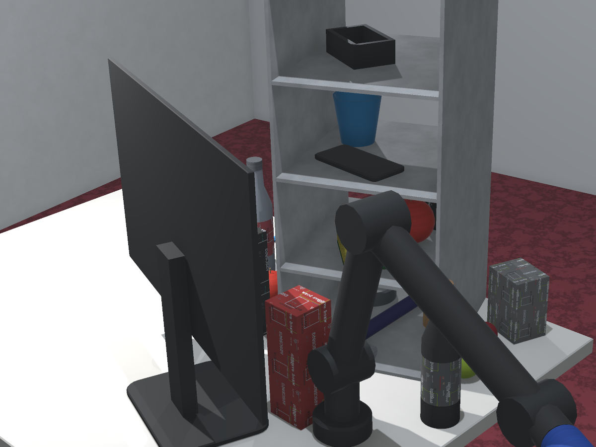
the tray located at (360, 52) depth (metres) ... 1.7
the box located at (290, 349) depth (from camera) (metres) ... 1.6
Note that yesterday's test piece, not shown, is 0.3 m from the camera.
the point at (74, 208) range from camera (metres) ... 2.4
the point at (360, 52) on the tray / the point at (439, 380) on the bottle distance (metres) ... 0.5
